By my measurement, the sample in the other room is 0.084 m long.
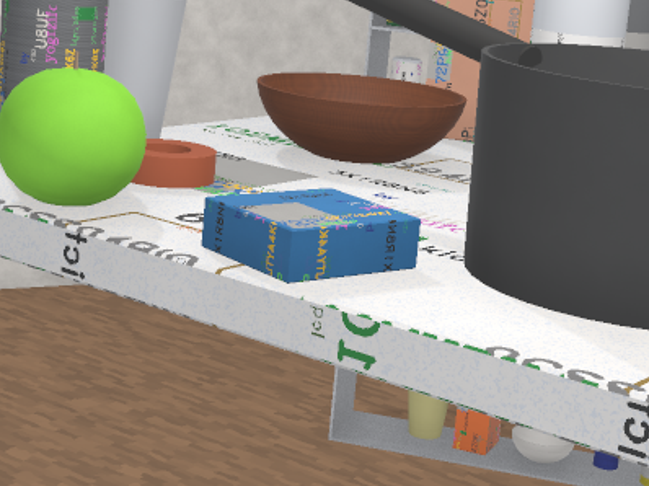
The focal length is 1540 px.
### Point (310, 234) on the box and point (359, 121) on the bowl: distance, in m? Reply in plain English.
Around 0.296 m.

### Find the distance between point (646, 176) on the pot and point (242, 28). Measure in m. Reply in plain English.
About 3.058 m, straight-line.

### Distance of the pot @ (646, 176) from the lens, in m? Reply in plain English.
Roughly 0.717 m from the viewpoint.

